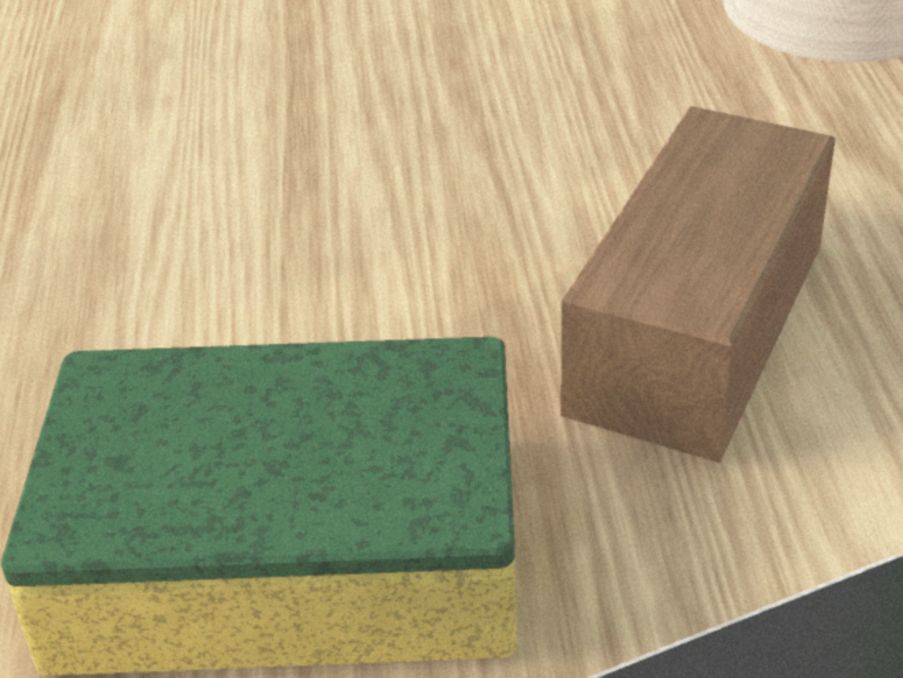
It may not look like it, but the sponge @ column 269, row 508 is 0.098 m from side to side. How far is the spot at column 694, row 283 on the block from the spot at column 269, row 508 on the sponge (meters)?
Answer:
0.111
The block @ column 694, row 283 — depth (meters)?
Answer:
0.34
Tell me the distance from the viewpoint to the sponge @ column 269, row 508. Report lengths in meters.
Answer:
0.293
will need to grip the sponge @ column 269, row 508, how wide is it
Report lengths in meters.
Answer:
0.098
